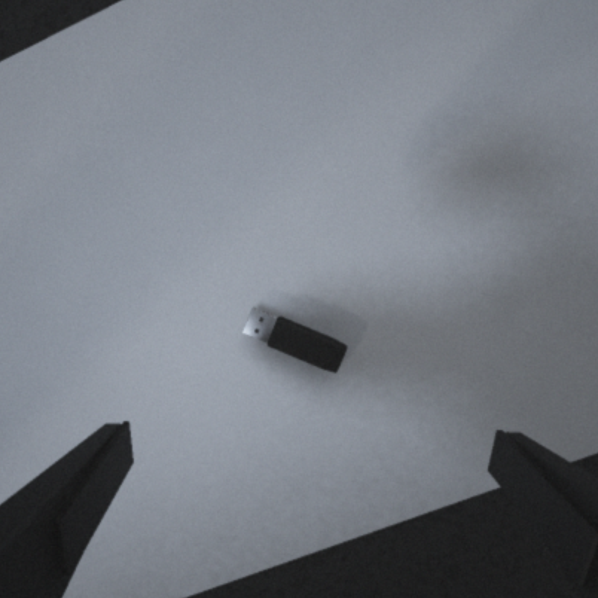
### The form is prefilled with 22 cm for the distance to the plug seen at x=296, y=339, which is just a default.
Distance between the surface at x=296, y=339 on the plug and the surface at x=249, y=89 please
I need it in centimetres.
11 cm

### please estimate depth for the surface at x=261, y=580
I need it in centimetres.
16 cm

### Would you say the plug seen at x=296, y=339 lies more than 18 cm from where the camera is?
no

